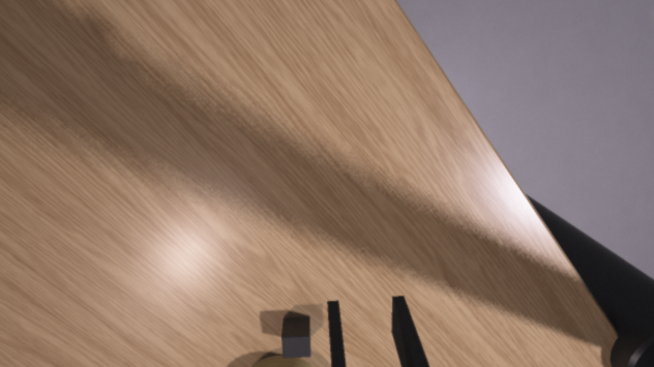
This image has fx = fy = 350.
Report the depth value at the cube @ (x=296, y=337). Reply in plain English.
Relative to the camera, the cube @ (x=296, y=337) sits at a depth of 0.268 m.

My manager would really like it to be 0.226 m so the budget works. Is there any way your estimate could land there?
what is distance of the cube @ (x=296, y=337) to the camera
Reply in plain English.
The distance from the camera to the cube @ (x=296, y=337) is 0.268 m.

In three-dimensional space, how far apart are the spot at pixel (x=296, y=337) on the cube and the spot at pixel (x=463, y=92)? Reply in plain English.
In the real scene, the spot at pixel (x=296, y=337) on the cube and the spot at pixel (x=463, y=92) are separated by 1.032 m, point to point.

